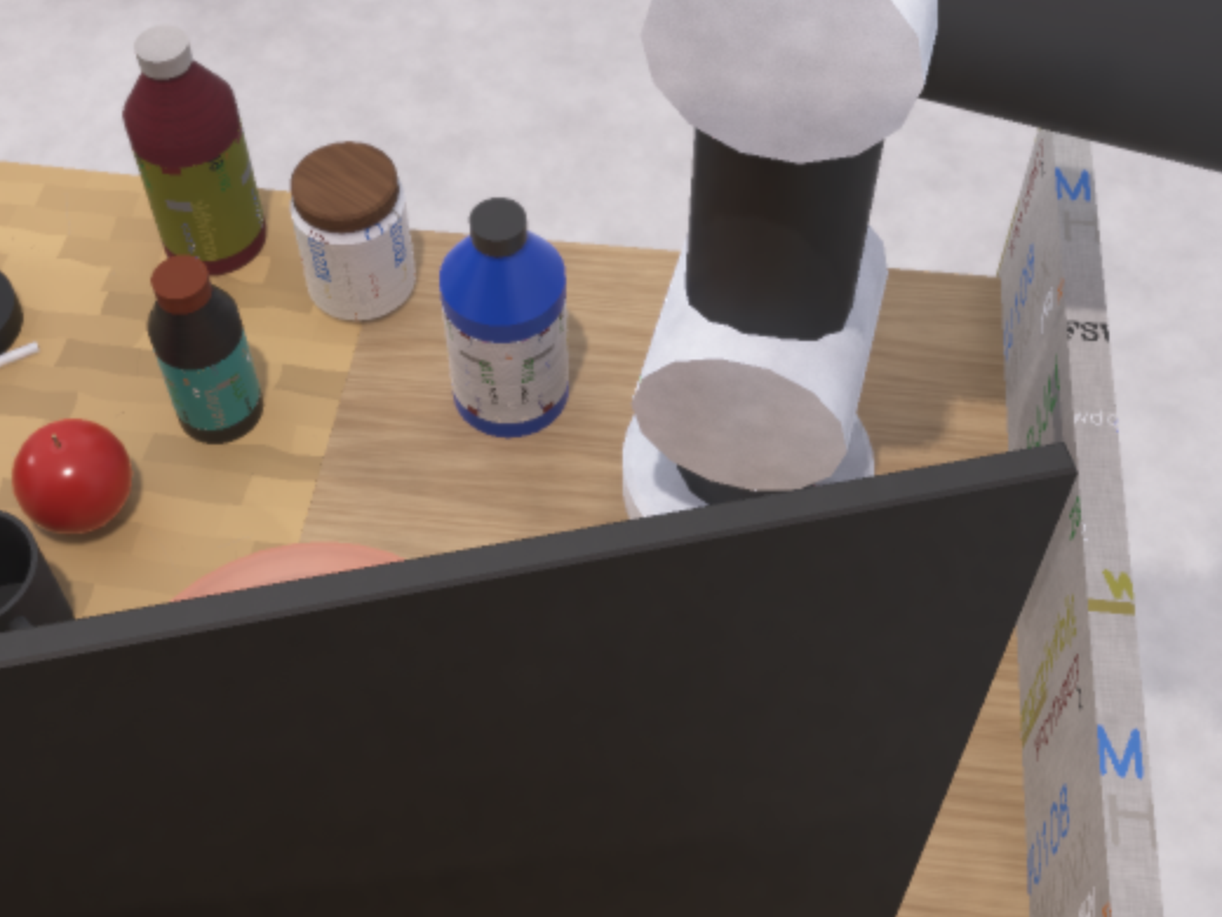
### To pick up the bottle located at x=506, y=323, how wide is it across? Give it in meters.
0.064 m.

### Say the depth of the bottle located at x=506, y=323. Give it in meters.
0.884 m.

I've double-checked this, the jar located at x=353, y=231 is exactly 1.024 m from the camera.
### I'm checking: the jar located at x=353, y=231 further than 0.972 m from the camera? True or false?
True.

